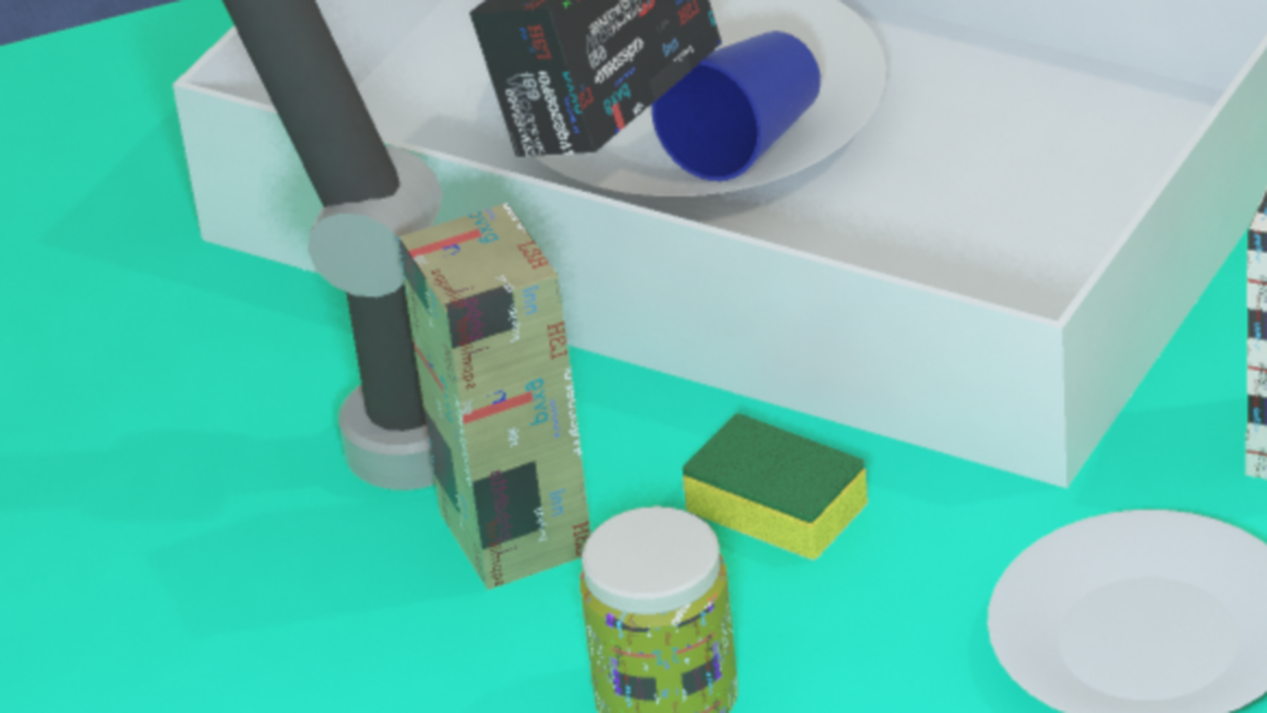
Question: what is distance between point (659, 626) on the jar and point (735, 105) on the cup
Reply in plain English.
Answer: 0.57 m or so.

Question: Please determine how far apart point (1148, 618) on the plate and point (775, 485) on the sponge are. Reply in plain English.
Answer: Roughly 0.23 m.

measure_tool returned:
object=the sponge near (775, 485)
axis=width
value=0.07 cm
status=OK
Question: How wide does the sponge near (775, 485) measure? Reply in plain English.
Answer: Roughly 0.07 m. The 0.07 cm figure must have the wrong number or unit.

